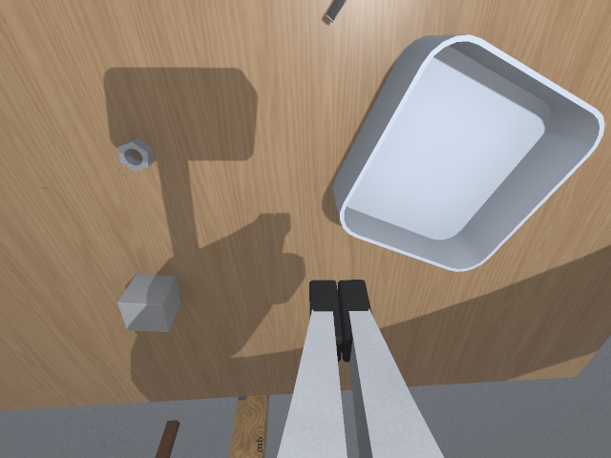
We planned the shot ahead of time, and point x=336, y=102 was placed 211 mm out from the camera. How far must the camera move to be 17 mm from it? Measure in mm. 194 mm
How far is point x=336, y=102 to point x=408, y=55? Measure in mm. 53 mm
